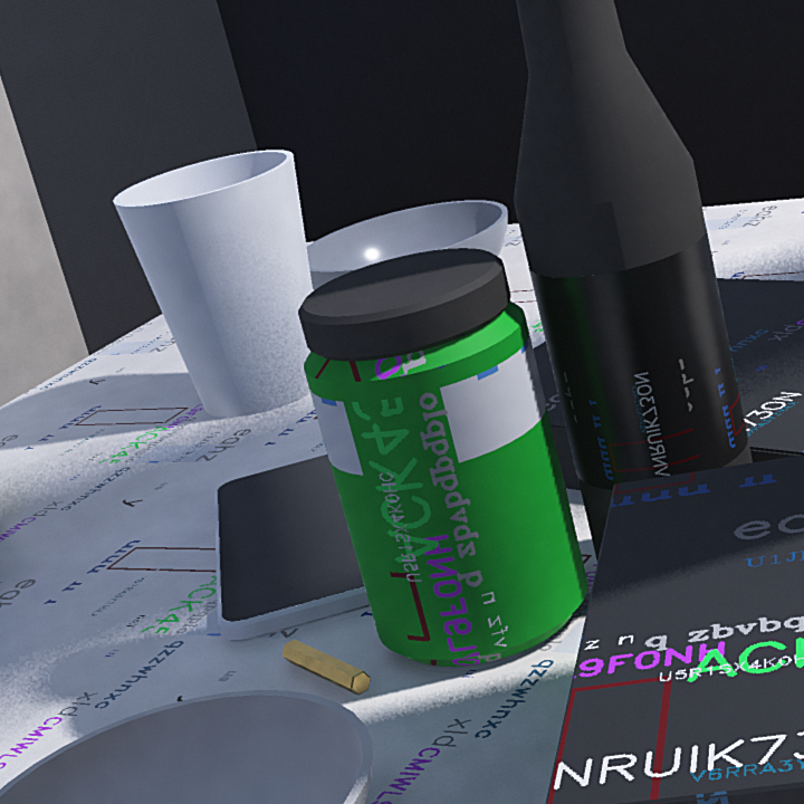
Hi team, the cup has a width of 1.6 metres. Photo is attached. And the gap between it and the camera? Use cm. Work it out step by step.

1.6 metres can't be right, so I'll go by the picture.
Actual span ≈ 7.5 cm
Endpoints: (159, 305), (308, 268)
Span in the image = √((308 − 159)² + (305 − 268)²) = 154 px
Focal length ≈ 1850 px
Depth = focal length × actual span ÷ span in the image = 1850 × 7.5 ÷ 154 = 90.1 cm
